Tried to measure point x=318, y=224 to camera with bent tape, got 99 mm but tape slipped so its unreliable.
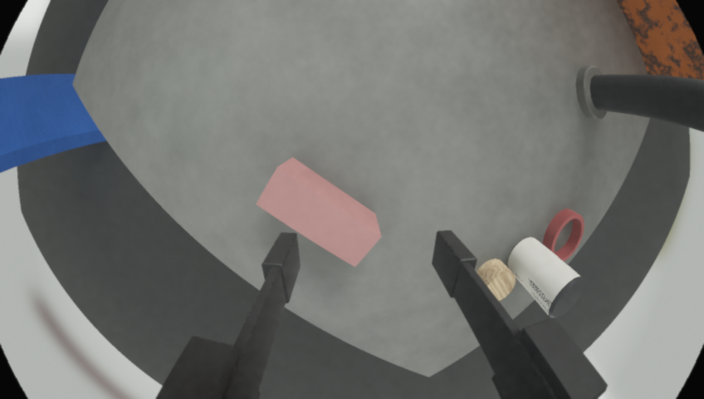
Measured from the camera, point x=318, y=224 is 219 mm away.
